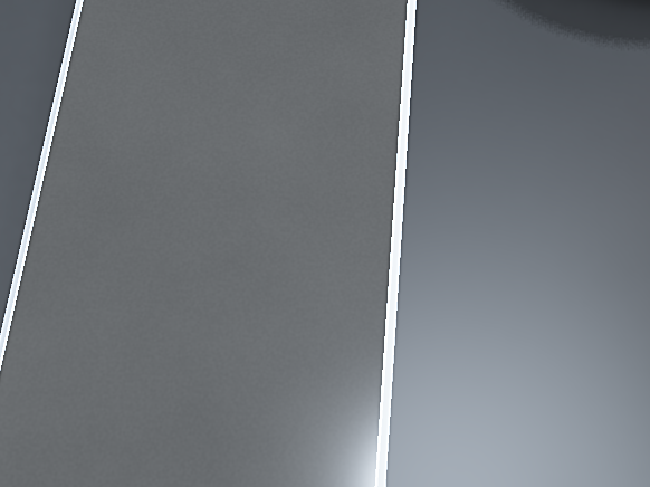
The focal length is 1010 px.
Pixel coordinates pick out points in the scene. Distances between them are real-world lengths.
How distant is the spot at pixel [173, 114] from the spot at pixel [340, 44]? 3.8 centimeters
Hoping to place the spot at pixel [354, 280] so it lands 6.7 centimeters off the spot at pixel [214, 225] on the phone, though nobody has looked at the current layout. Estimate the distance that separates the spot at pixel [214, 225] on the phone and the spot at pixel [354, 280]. 2.9 centimeters
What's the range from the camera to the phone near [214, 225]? 19.5 centimeters
